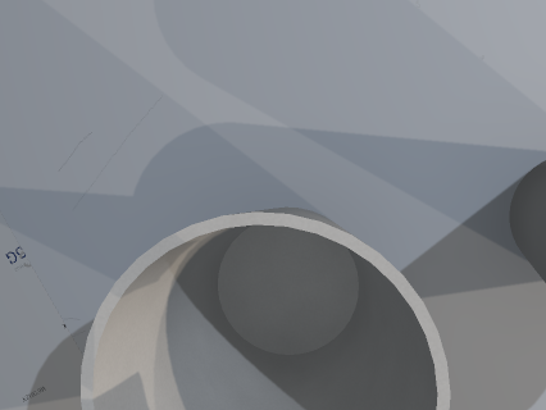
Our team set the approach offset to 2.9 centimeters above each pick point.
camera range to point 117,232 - 28 centimeters.
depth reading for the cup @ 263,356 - 27.2 centimeters.
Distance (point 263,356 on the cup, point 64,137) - 11.7 centimeters.
